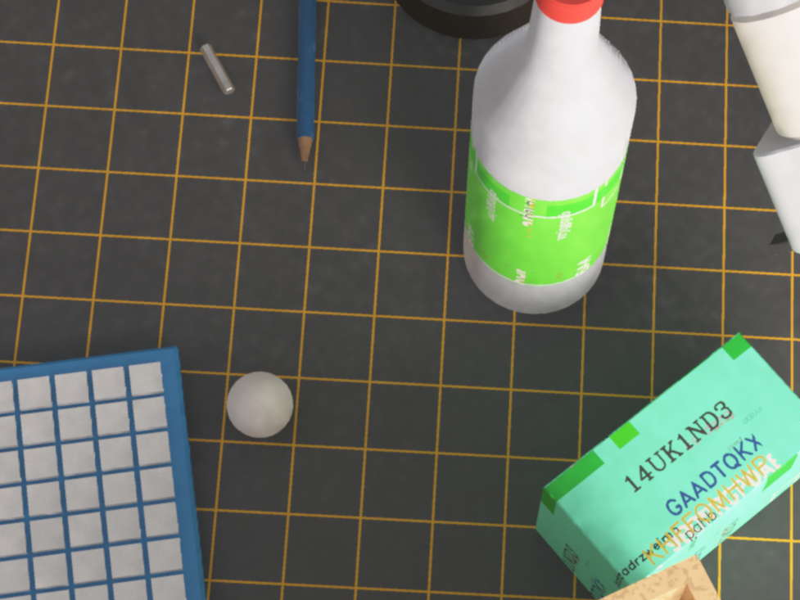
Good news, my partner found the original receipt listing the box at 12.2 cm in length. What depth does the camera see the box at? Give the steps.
Real size ≈ 12.2 cm, as given
Endpoints: (568, 566), (789, 389)
Size in pixels = √((789 − 568)² + (566 − 389)²) = 283 px
Focal length ≈ 2390 px
Depth = focal length × real size ÷ size in pixels = 2390 × 12.2 ÷ 283 = 103.0 cm
